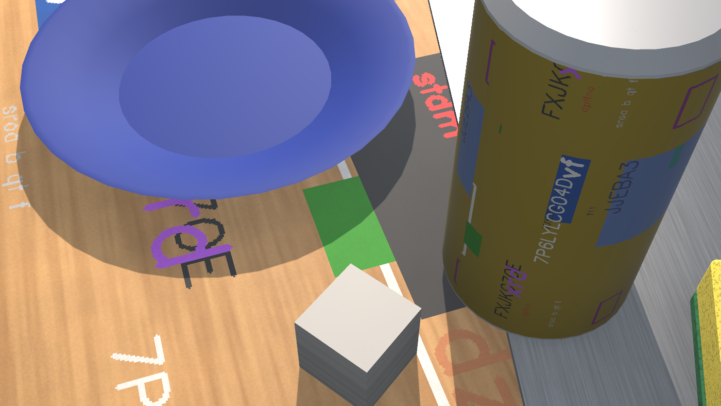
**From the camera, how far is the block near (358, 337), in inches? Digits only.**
9.6

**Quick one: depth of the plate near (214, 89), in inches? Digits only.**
13.7

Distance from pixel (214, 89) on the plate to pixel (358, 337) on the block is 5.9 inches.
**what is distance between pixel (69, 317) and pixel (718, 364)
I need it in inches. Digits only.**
8.3

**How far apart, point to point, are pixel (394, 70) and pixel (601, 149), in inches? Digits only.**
5.9

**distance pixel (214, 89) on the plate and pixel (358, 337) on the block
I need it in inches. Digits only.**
5.9

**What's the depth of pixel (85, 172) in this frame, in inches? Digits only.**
11.6

